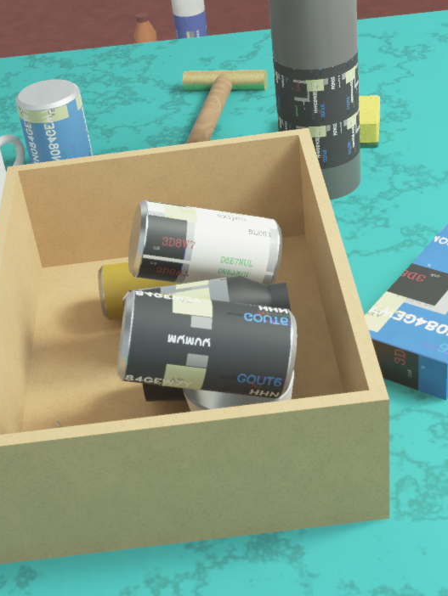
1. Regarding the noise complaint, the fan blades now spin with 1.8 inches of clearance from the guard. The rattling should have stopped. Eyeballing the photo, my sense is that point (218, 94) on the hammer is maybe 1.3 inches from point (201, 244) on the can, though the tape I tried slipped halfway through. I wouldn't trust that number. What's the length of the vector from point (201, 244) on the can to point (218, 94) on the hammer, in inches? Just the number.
20.2
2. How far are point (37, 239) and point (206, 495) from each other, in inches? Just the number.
16.5
